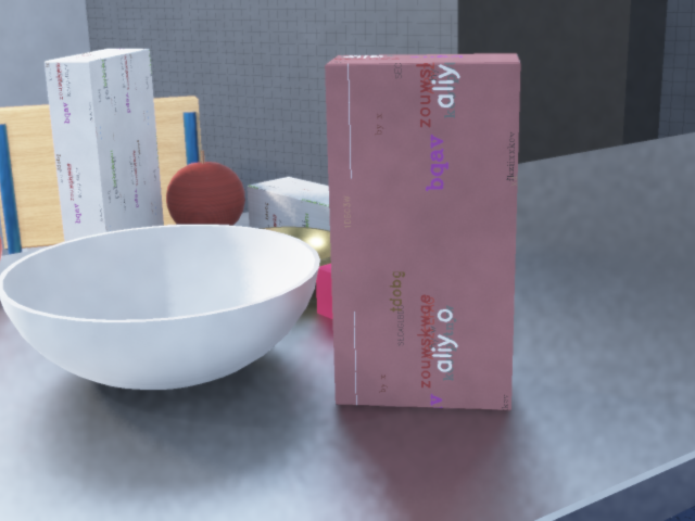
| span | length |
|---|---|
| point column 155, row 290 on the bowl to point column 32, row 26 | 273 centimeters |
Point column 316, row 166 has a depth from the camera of 290.5 centimeters.
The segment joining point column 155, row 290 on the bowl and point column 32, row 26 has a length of 273 centimeters.
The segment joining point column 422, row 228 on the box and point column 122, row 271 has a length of 18.9 centimeters.
